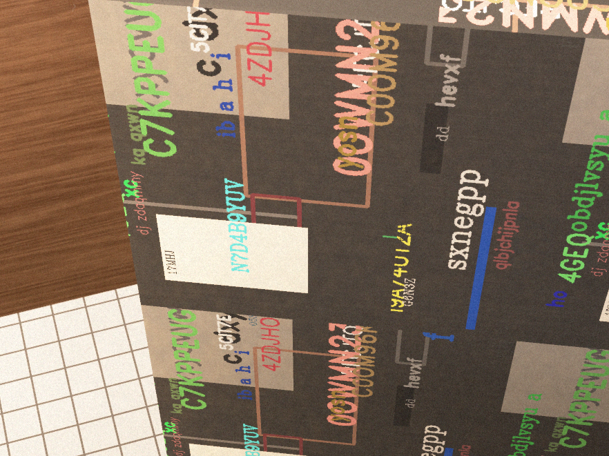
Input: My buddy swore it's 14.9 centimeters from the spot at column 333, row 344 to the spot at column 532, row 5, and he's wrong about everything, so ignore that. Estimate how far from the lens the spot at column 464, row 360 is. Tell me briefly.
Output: Around 48.9 centimeters.
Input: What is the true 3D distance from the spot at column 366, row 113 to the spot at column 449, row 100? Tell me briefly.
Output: 2.6 centimeters or so.
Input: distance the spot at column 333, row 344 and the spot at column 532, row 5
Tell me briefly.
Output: About 17.6 centimeters, straight-line.
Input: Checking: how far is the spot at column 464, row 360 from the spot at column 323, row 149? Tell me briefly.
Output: Somewhere around 12.6 centimeters.
